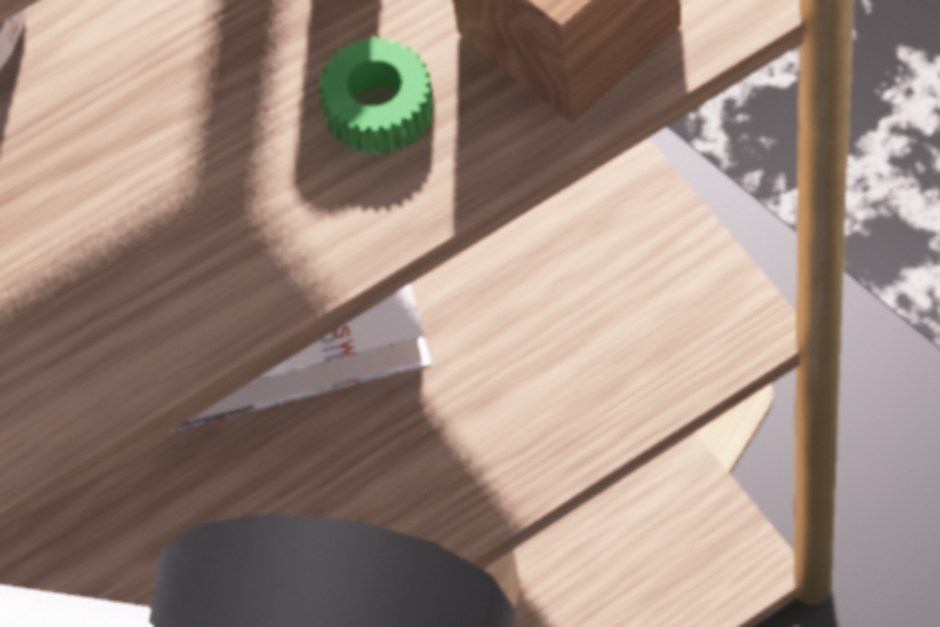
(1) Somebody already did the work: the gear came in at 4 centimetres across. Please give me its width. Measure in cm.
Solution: Edge to edge, the gear spans 4 centimetres.
